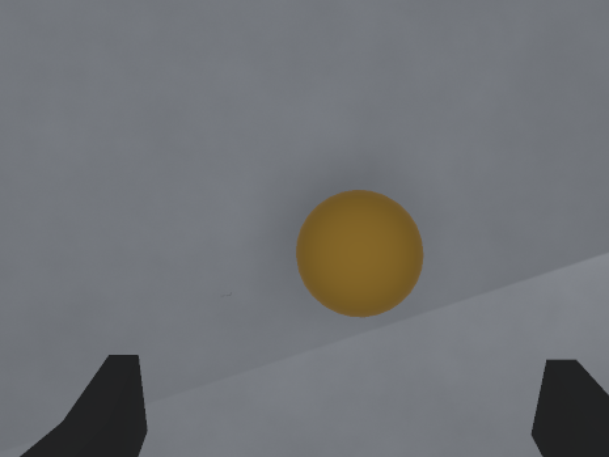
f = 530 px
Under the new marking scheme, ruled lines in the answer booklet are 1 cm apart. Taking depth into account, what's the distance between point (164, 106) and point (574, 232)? 25.4 cm
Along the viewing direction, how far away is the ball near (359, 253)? 24.9 cm
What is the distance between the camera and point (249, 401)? 33.3 cm
